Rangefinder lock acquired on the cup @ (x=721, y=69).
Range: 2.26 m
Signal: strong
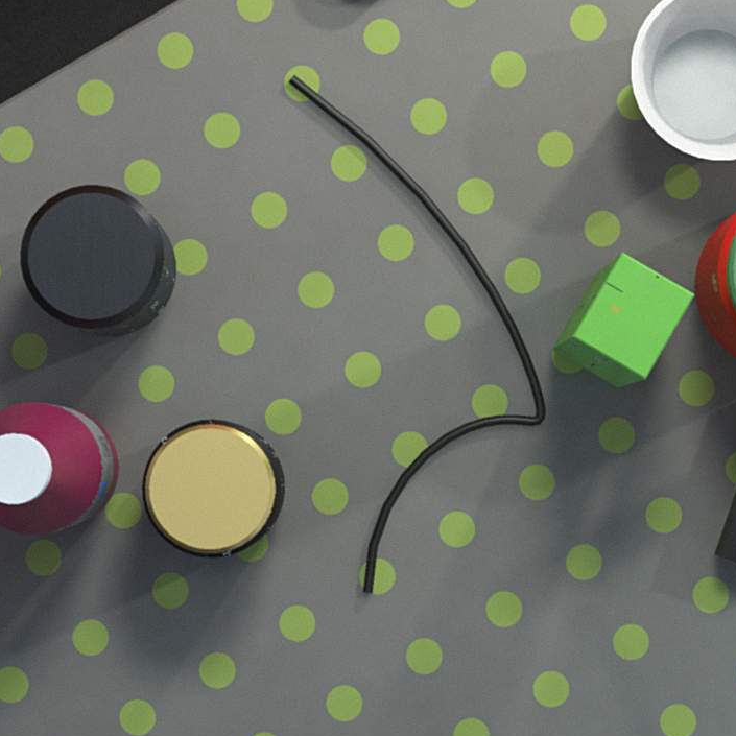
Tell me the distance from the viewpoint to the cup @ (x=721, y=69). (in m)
2.26 m
